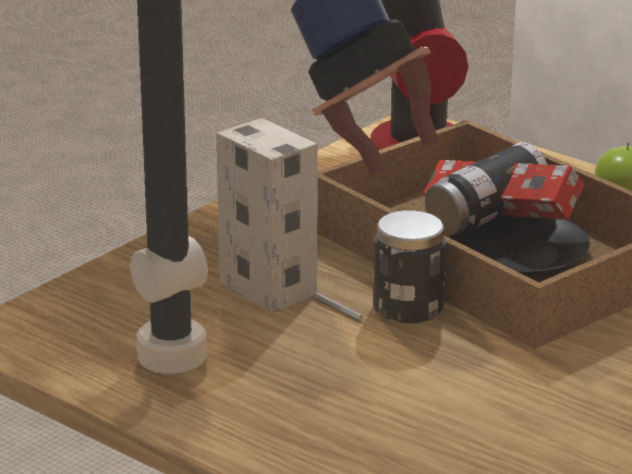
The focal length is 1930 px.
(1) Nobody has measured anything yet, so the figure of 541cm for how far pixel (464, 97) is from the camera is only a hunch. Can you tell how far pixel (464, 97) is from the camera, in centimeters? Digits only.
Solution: 466
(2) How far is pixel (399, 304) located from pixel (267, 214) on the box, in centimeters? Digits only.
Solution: 18
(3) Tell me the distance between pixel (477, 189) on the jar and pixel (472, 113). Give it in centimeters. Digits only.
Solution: 234
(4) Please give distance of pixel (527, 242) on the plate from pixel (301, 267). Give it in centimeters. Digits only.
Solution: 30
